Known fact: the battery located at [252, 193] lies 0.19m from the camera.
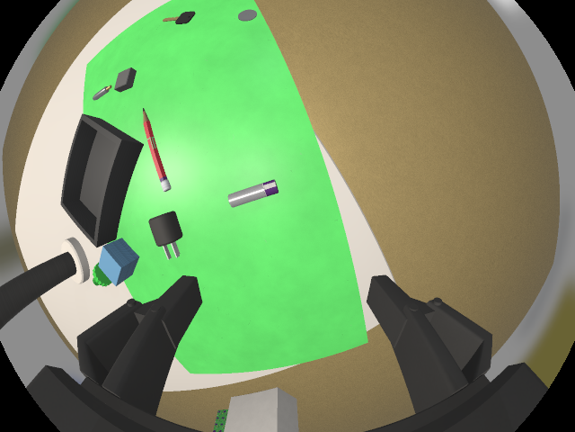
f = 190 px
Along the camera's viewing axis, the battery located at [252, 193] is 0.19m out.
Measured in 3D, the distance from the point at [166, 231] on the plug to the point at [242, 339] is 0.186m.
